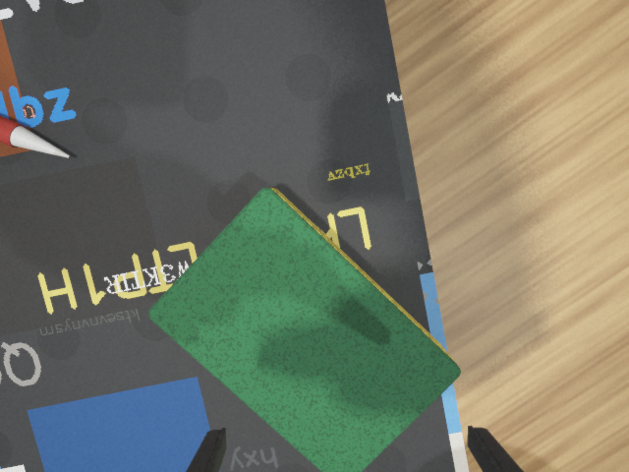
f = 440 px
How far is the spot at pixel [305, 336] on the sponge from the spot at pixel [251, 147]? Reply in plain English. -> ~8.2 cm
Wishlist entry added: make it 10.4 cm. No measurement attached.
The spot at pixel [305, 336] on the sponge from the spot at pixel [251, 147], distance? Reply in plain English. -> I'd say 8.2 cm.
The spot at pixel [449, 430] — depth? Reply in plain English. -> The camera is 20.2 cm from the spot at pixel [449, 430].
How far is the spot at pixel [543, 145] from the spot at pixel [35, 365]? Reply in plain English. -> Around 24.4 cm.
